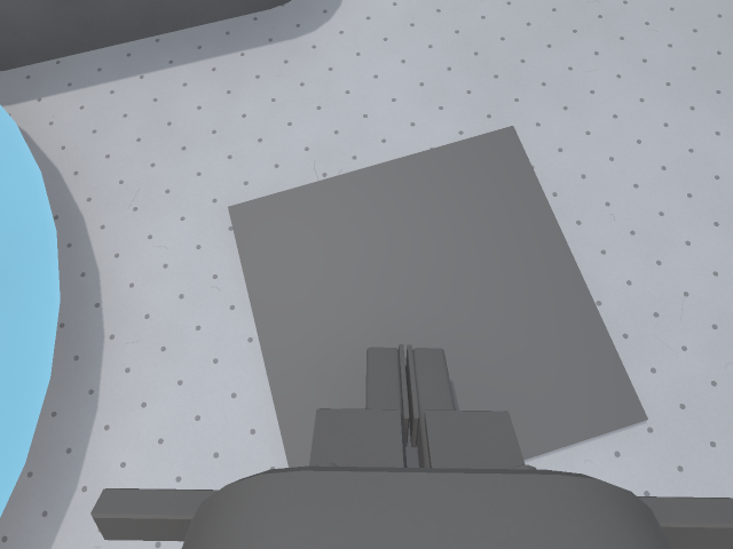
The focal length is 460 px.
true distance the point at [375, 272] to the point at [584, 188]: 7.8 centimeters
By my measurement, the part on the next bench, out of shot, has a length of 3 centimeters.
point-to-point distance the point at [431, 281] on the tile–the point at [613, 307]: 5.8 centimeters
